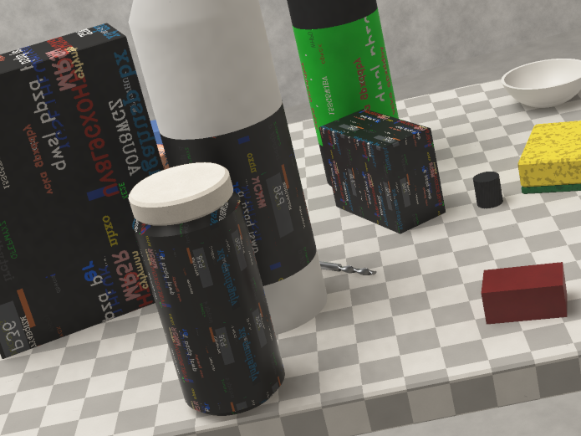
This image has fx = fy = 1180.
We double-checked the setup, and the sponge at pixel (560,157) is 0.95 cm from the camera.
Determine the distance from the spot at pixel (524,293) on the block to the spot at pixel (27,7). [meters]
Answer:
2.834 m.
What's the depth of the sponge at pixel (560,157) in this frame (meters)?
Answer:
About 0.949 m, going by the photo. Is 0.95 cm a typo?
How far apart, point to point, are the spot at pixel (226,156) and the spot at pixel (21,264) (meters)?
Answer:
0.2 m.
